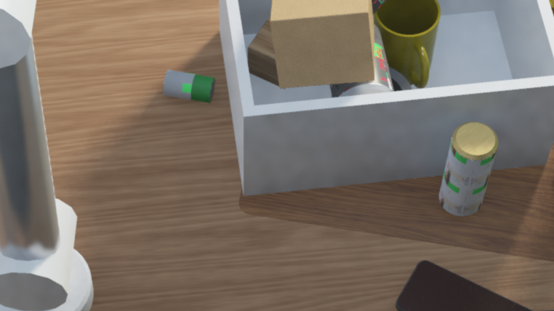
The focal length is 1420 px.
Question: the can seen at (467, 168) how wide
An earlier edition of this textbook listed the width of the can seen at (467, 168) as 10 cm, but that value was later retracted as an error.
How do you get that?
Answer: Distance from the camera: about 165.3 cm
Endpoints: (446, 164), (489, 174)
Span in the image = sqrt((489 - 446)^2 + (174 - 164)^2) = 44 px
True span = distance from the camera * span in the image / focal length = 165.3 * 44 / 1420 = 5.1 cm
